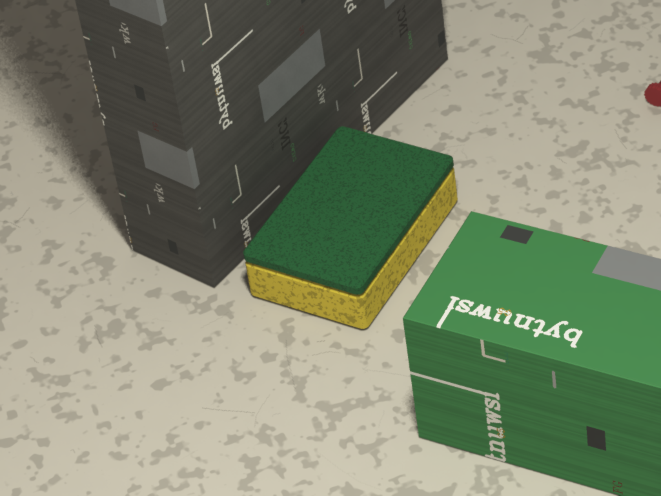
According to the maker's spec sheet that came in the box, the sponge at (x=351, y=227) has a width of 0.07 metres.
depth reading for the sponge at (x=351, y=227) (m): 1.29
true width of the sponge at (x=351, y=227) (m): 0.07
